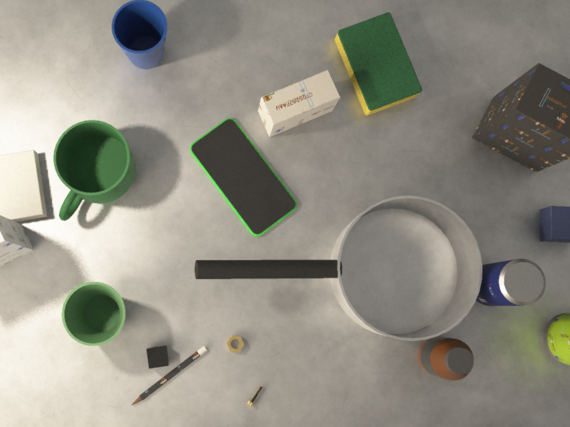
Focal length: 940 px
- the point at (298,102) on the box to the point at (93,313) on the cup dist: 37 cm.
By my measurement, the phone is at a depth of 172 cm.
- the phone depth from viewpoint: 172 cm.
